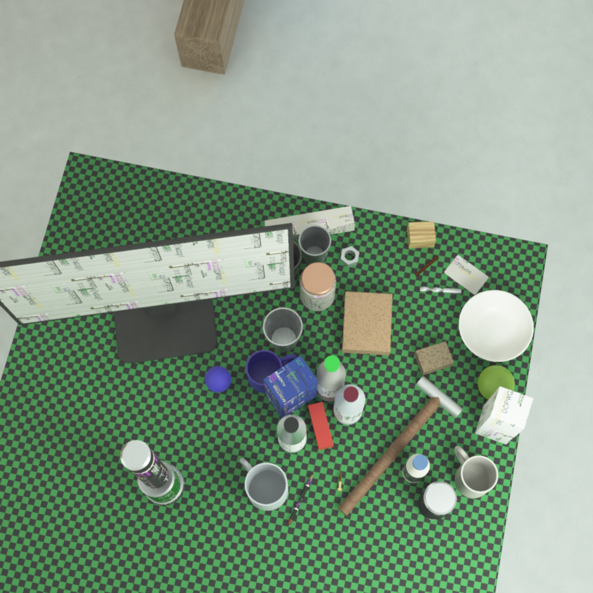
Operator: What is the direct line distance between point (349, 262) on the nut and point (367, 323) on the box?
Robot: 0.15 m
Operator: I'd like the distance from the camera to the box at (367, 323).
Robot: 2.28 m
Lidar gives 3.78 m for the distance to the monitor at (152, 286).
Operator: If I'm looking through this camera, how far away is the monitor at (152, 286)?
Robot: 3.78 m
